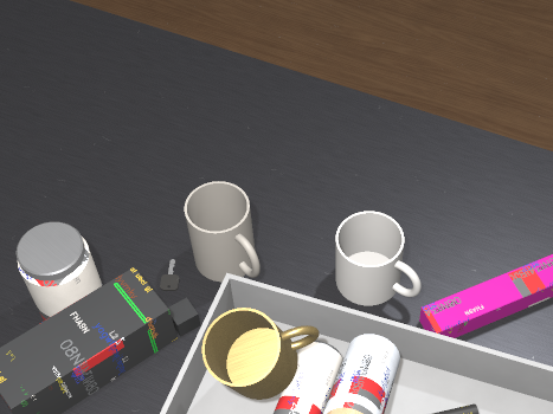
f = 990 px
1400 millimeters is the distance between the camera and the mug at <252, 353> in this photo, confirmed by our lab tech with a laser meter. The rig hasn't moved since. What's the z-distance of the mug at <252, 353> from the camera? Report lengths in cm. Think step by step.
Distance = 140.0 cm, as given
Answer: 140.0 cm
